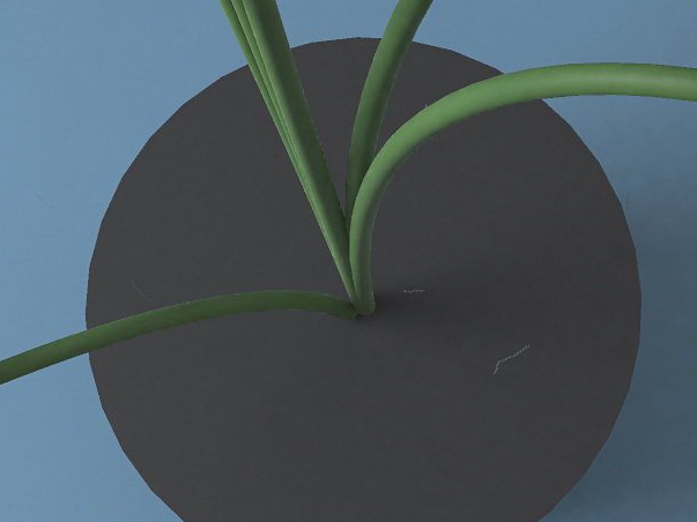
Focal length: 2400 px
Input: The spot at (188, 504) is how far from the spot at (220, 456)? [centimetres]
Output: ~1.2 centimetres
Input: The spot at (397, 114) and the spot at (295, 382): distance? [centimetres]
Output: ~6.1 centimetres
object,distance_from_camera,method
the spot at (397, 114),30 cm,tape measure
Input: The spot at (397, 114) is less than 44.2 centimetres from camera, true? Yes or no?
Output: yes
